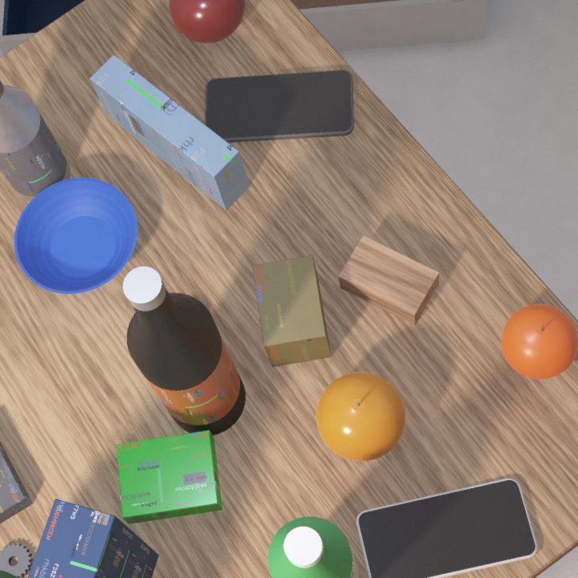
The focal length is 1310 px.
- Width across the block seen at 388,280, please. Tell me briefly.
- In reality, the block seen at 388,280 is 2.1 in wide.
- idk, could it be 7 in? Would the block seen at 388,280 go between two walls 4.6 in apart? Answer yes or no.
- Yes.
